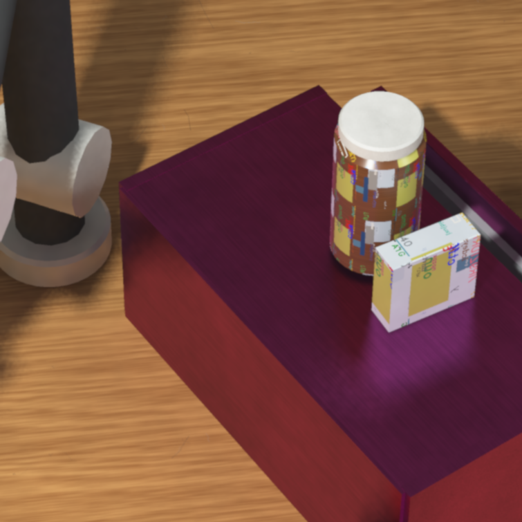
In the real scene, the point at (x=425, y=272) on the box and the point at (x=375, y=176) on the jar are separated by 0.3 ft, point to point.
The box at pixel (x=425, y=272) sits 6.9 ft from the camera.
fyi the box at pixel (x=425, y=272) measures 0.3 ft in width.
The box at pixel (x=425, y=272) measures 0.3 ft across.
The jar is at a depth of 6.6 ft.
